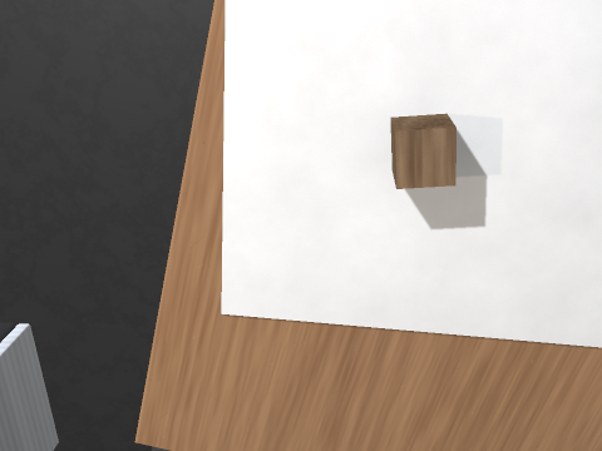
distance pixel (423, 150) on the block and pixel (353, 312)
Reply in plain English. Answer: It comes to 15 cm.
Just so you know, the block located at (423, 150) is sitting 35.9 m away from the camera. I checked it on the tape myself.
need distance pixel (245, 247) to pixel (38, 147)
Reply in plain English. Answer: Somewhere around 88.5 cm.
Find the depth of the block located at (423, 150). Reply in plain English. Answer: I think there's been a mix-up: it looks like 35.9 cm, not 35.9 m.
